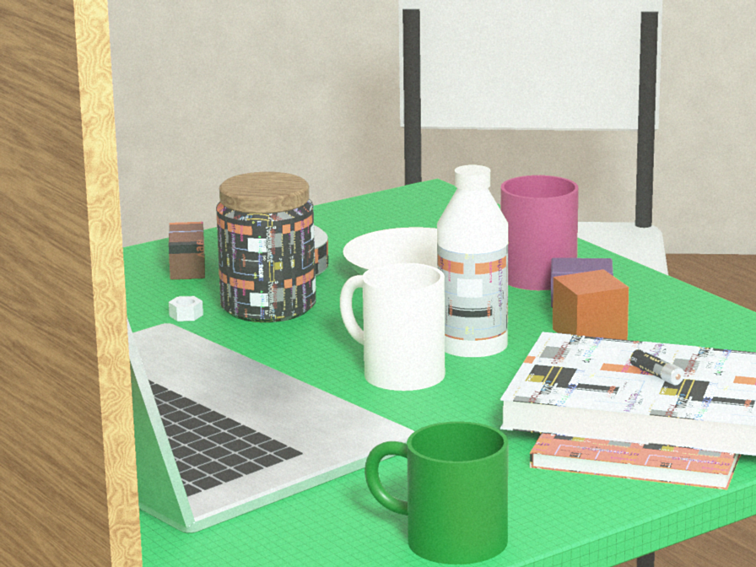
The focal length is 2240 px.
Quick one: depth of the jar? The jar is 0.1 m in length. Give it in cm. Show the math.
Physical size ~ 10.0 cm (given)
Edges: (263, 171), (268, 321)
Apparent size = sqrt((268 - 263)**2 + (321 - 171)**2) = 150 px
Distance = focal length * physical size / apparent size = 2240 * 10.0 / 150 = 149.3 cm
